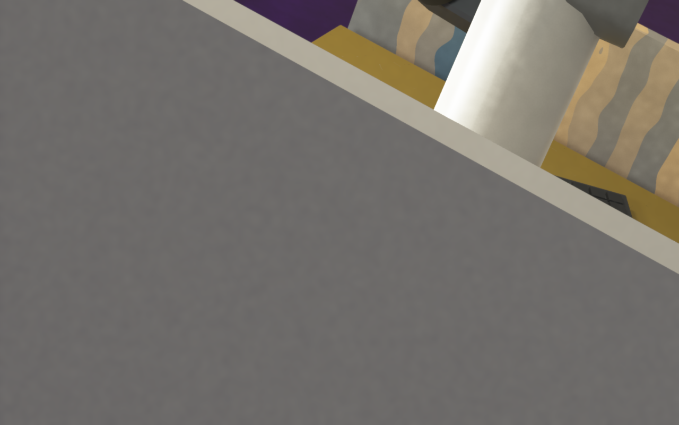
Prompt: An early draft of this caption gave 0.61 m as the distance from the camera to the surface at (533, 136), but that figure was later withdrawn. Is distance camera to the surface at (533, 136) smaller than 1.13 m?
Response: Yes.

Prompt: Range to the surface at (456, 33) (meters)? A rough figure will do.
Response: Maybe 1.67 m.

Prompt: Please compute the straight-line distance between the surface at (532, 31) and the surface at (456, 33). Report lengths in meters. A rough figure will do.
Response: ~0.99 m

